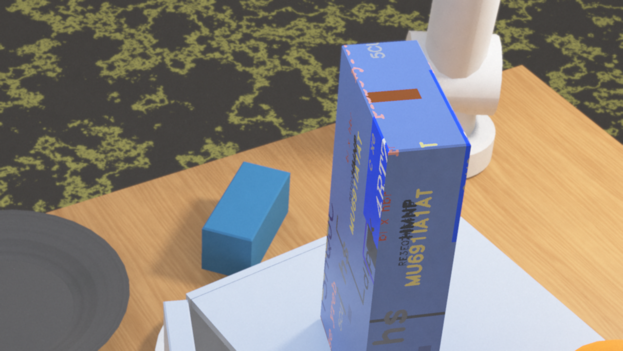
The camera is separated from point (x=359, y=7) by 3 m.
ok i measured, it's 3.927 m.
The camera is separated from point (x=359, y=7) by 3.927 m.
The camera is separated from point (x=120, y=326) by 1.478 m.
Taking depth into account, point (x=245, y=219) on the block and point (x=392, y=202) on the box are 0.733 m apart.
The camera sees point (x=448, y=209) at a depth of 0.825 m.
